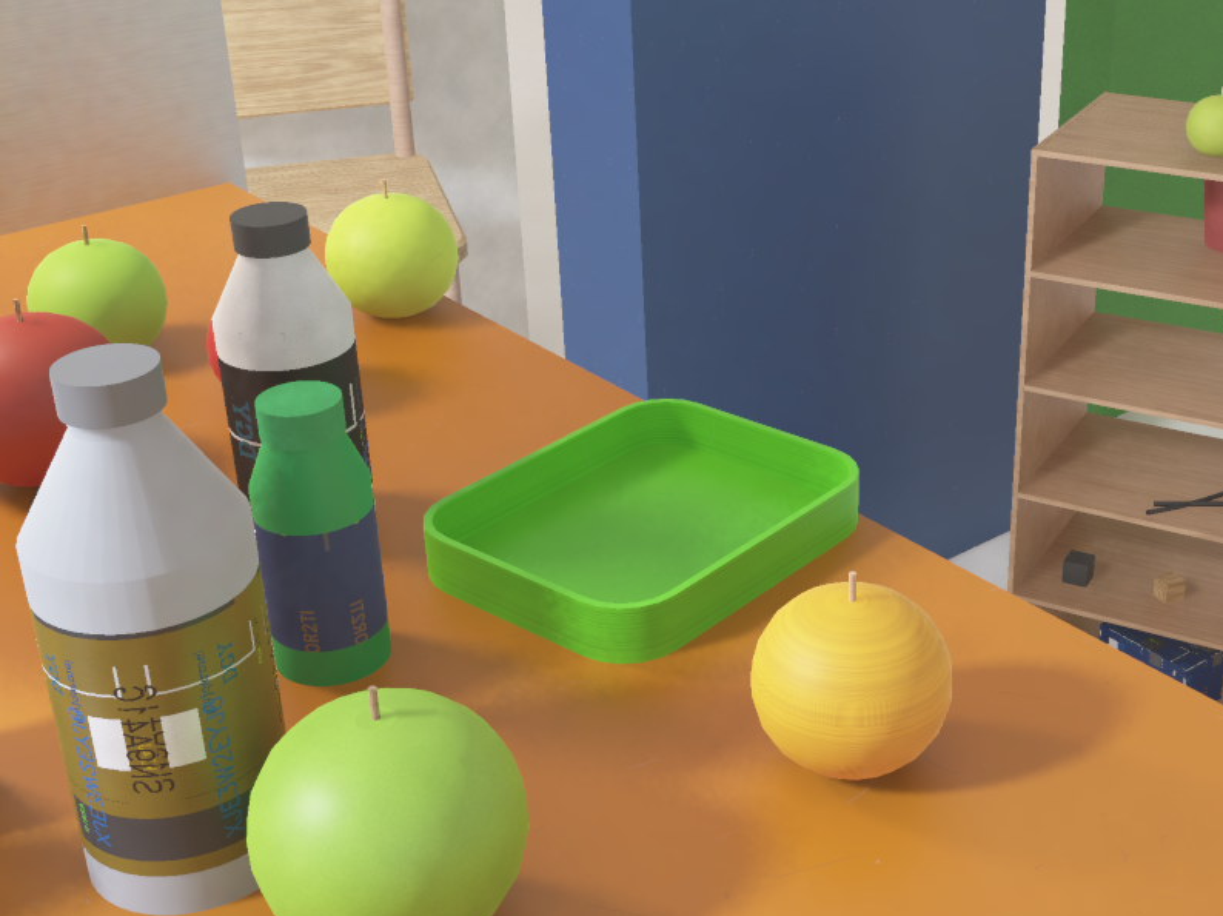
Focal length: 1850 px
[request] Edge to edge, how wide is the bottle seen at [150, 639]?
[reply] 65 millimeters.
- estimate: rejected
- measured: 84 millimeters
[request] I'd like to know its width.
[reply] 84 millimeters.
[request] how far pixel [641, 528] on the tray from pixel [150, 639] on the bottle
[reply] 363 millimeters.
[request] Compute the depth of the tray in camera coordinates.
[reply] 999 millimeters.
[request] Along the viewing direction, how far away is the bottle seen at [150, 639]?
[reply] 676 millimeters.
